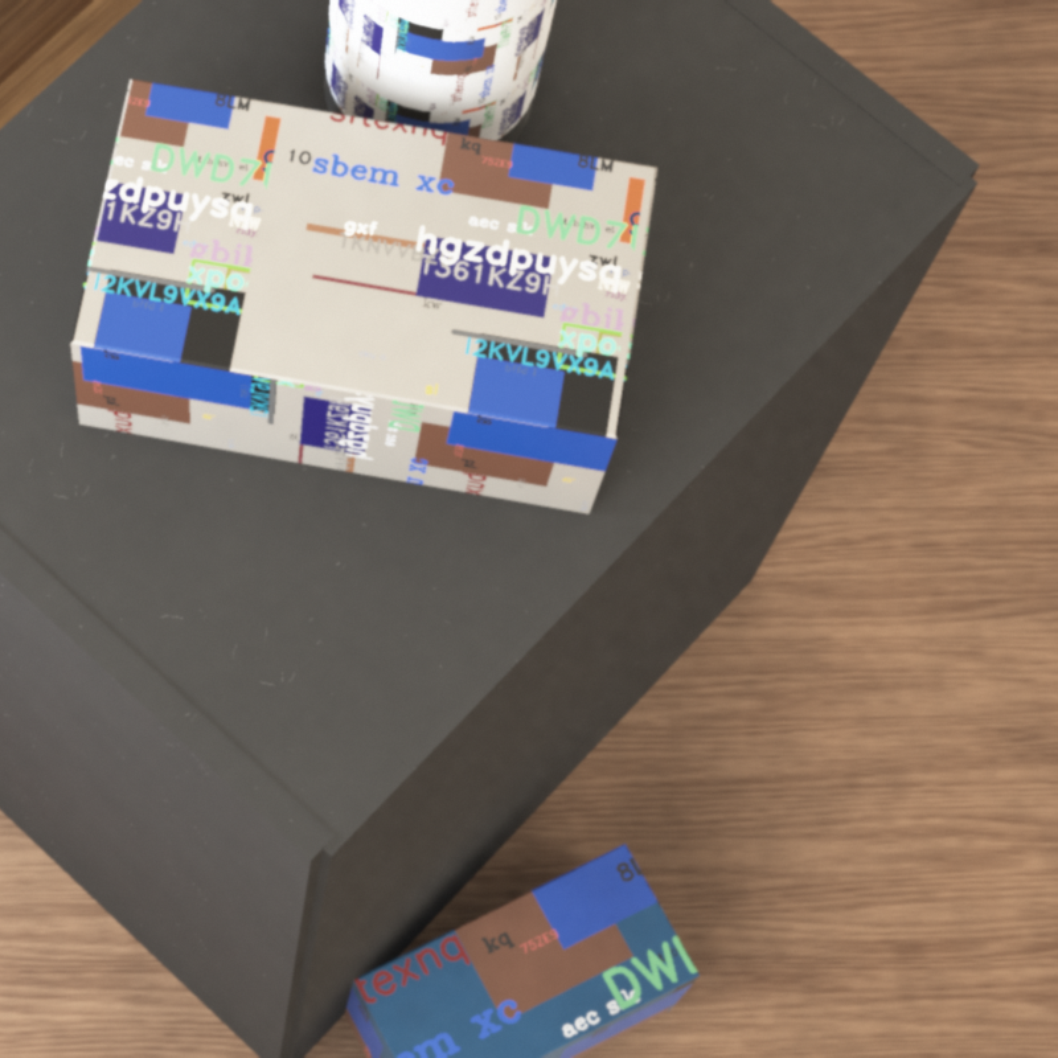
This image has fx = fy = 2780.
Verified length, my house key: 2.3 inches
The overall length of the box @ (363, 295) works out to 6.4 inches.
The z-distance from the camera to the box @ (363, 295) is 32.4 inches.
